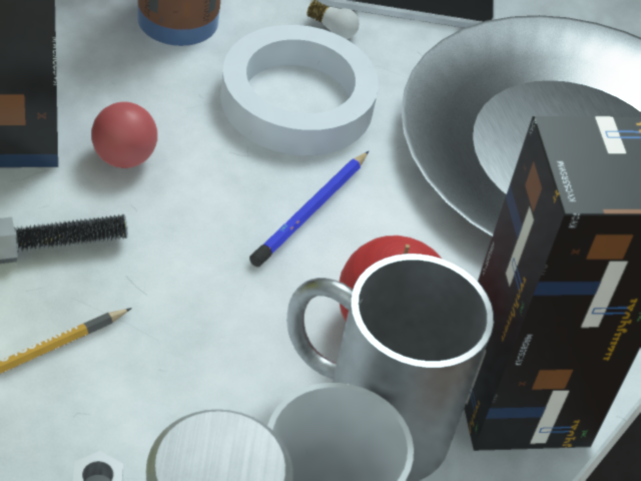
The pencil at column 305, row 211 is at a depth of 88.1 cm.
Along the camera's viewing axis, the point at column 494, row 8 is 105.2 cm out.
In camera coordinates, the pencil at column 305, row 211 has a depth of 88.1 cm.
